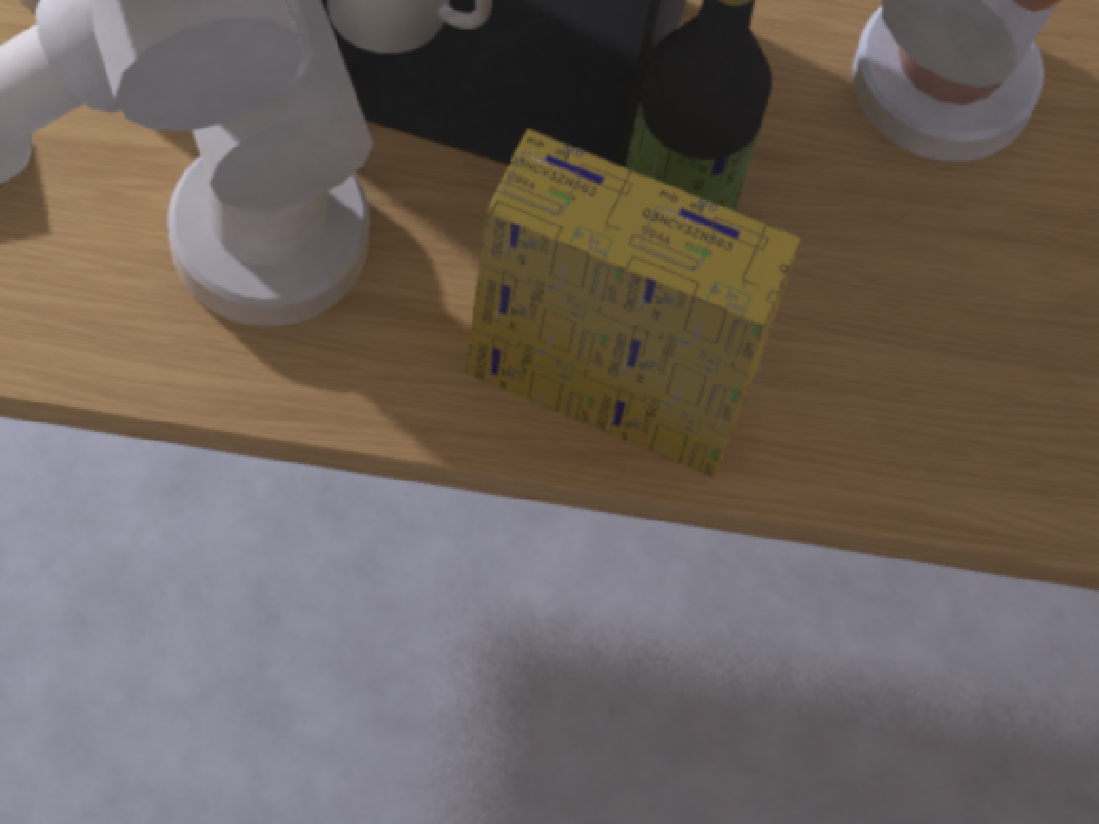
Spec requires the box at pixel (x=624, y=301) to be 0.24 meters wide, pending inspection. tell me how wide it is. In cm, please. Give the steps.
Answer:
Depth ≈ 146.7 cm
Opposite edges: (482, 248), (759, 359)
Apparent span = √((759 − 482)² + (359 − 248)²) = 298 px
Focal length ≈ 2530 px
Physical span = depth × apparent span / focal length = 146.7 × 298 / 2530 = 17.3 cm
